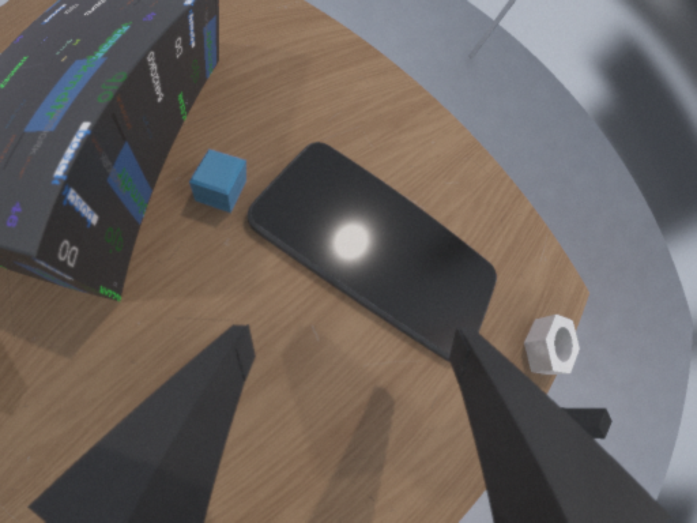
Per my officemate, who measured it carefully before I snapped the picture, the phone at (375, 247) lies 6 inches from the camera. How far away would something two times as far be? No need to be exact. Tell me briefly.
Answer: Going by the figure you gave, it's 12 inches.
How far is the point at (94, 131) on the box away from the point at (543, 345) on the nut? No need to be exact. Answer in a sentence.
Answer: The Euclidean distance from the point at (94, 131) on the box to the point at (543, 345) on the nut measures 10 inches.
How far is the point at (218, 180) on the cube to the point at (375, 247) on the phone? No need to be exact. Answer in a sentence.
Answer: The direct distance between the point at (218, 180) on the cube and the point at (375, 247) on the phone works out to 3 inches.
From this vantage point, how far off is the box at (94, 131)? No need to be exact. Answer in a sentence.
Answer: The range from the camera to the box at (94, 131) is 3 inches.
